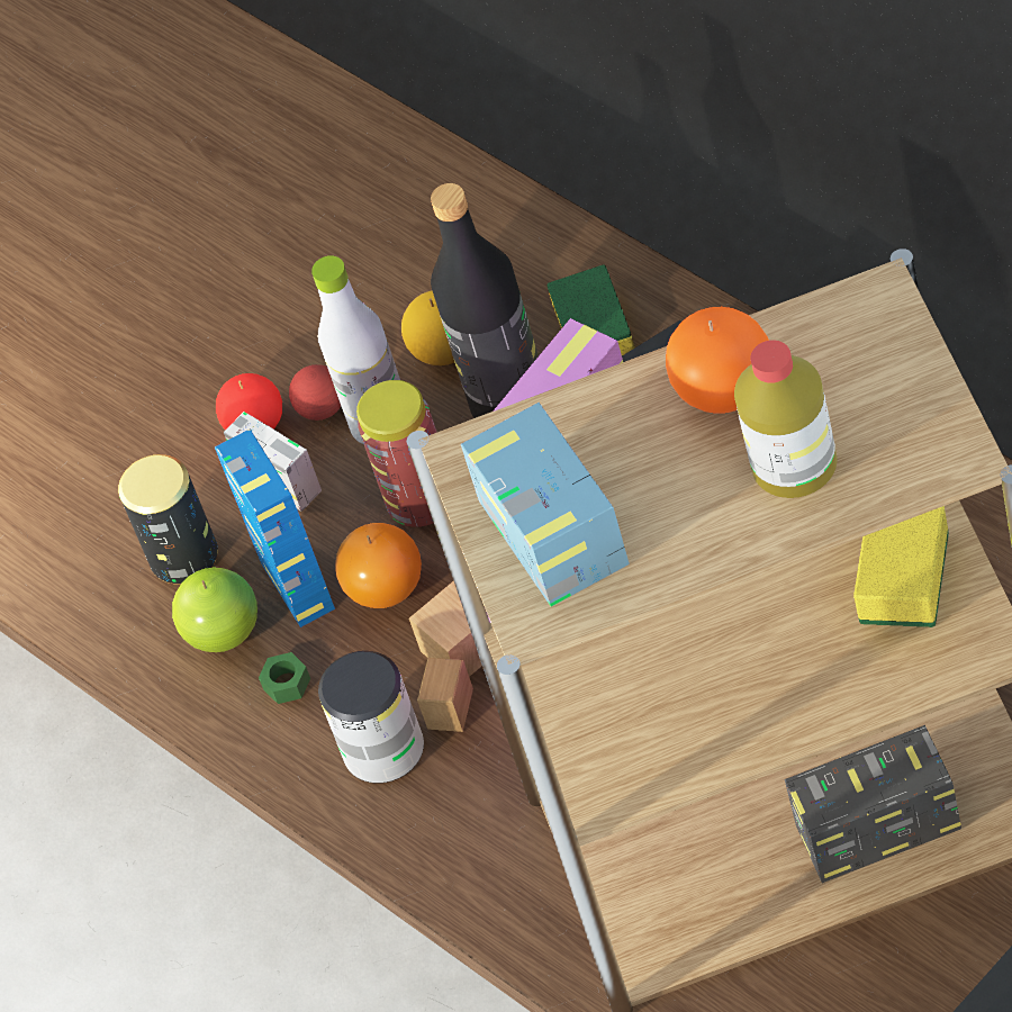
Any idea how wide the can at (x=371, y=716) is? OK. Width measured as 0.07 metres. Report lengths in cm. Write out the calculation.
True size ~ 7.0 cm (from the question)
So the width is 7.0 cm.
